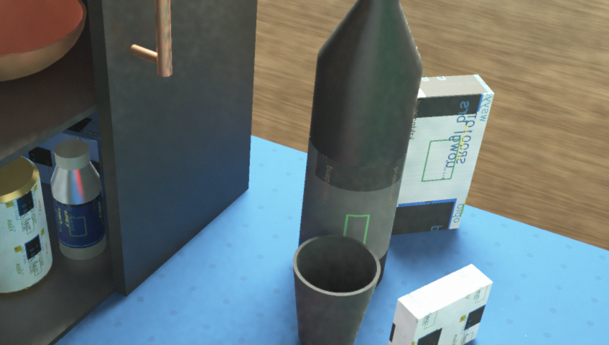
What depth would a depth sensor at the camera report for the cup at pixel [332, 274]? ~678 millimetres.
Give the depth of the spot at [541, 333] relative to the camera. ~705 millimetres.
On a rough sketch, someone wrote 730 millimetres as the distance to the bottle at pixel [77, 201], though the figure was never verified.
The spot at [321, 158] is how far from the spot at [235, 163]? ~173 millimetres.
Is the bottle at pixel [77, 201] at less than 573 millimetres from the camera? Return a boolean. False
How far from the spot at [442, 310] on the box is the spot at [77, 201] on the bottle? ~339 millimetres.
